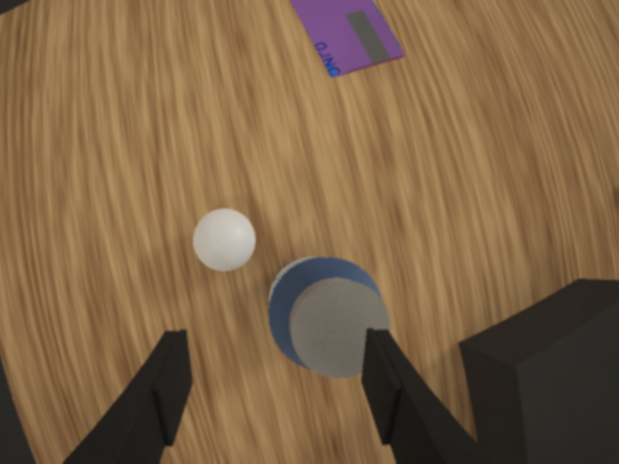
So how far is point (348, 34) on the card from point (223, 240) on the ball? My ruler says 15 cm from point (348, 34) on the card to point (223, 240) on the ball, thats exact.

15 cm

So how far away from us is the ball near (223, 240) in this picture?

16.9 cm

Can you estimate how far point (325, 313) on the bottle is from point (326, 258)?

3.3 cm

